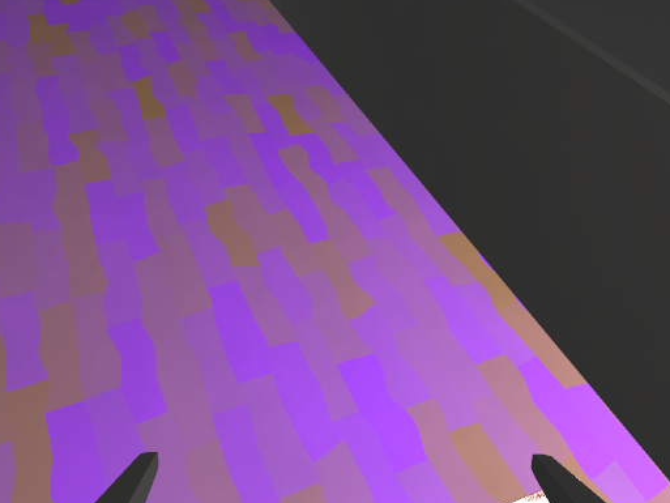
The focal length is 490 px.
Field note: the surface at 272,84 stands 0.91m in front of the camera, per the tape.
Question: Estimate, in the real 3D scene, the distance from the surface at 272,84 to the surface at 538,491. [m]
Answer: 0.763m

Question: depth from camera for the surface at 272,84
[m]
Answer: 0.91m

